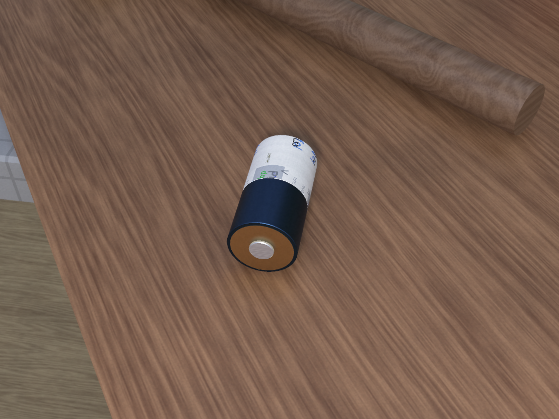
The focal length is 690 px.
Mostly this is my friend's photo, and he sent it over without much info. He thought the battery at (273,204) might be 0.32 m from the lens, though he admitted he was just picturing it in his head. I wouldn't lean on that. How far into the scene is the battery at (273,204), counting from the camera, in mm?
Roughly 246mm.

